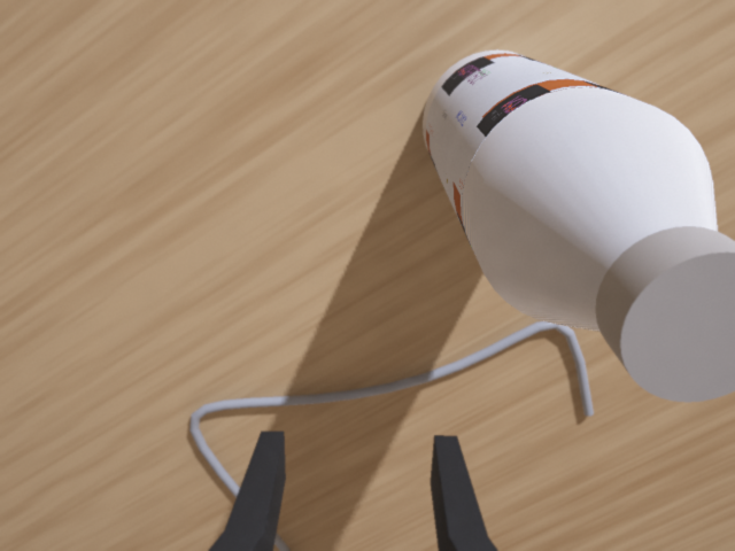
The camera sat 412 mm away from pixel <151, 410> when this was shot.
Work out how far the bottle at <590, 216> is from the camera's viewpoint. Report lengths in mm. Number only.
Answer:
158
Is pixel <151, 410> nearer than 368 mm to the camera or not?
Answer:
no
